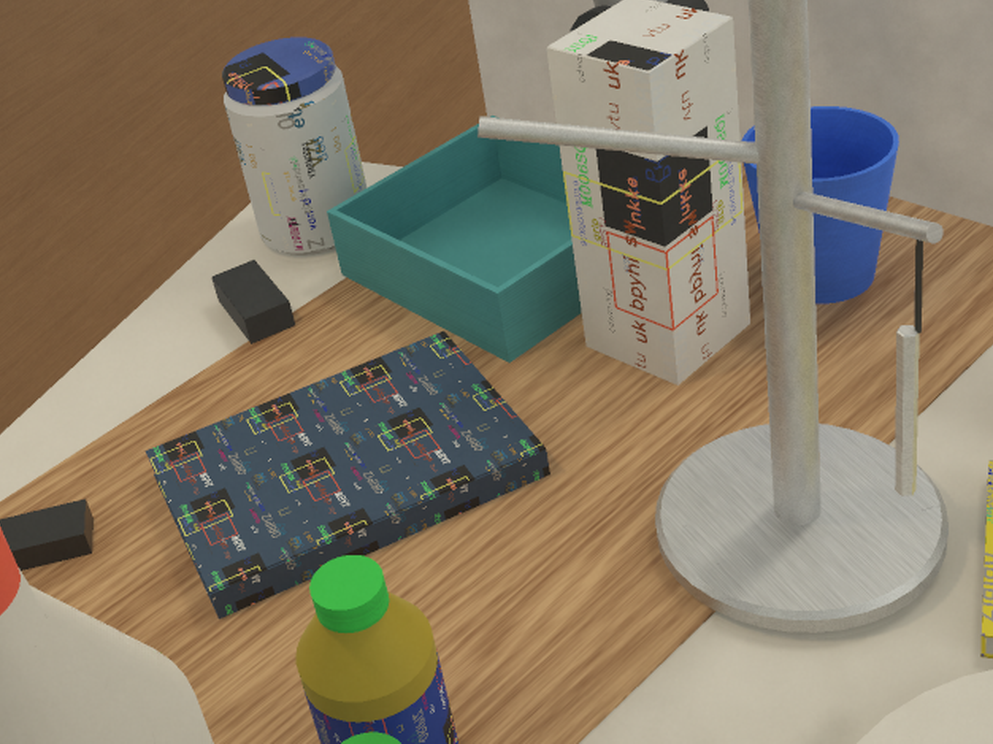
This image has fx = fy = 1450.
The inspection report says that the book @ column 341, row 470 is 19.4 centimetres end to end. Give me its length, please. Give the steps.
Actual span ≈ 19.4 cm (your figure)
There's nothing to calculate: the length is 19.4 cm.
